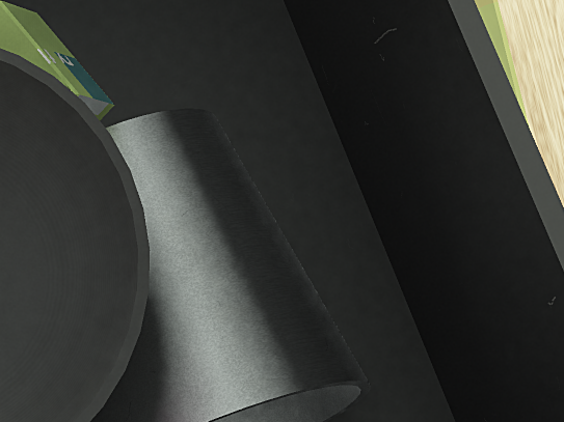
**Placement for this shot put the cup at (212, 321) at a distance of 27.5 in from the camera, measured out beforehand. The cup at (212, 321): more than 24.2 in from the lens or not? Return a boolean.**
true

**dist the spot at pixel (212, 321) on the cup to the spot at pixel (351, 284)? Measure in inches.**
4.6 in

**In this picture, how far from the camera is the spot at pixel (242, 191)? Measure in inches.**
Depth: 28.8 in.

